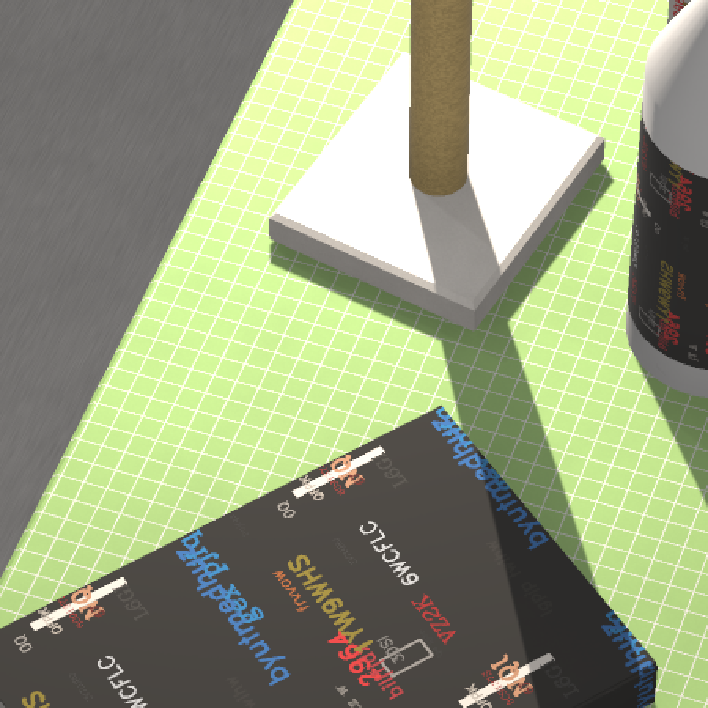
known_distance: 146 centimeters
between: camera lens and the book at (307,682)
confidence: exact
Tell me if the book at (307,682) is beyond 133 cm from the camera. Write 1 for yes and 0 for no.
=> 1
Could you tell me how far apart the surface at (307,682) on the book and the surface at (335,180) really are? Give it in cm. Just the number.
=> 25
